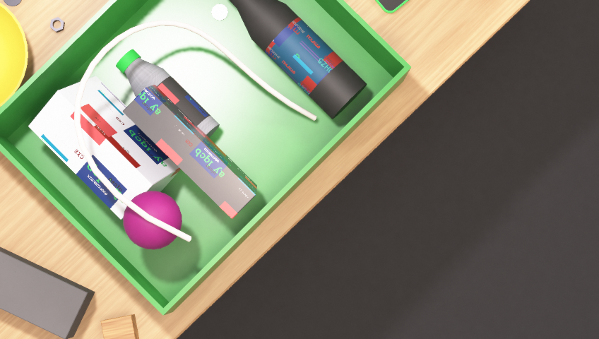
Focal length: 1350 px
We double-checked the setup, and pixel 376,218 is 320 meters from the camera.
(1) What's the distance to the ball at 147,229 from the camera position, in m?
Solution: 1.51 meters
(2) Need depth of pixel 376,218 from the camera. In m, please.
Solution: Roughly 2.28 meters. The 320 meters figure must have the wrong number or unit.
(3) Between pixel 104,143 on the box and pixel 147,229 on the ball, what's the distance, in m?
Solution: 0.12 meters
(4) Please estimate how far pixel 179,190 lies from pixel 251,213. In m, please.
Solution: 0.09 meters
